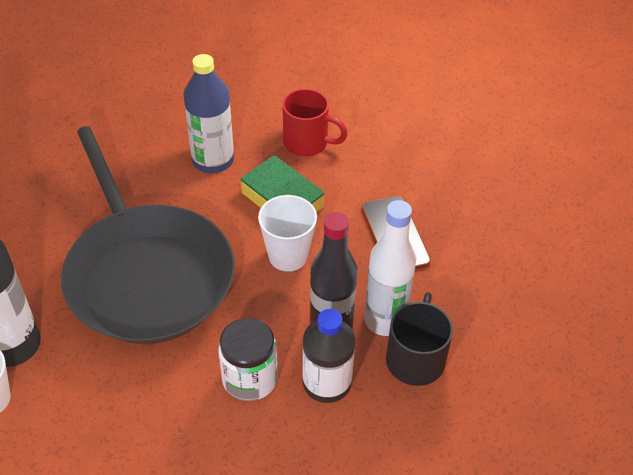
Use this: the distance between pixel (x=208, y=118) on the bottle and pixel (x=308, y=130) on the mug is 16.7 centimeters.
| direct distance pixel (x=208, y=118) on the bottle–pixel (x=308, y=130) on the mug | 16.7 centimeters |
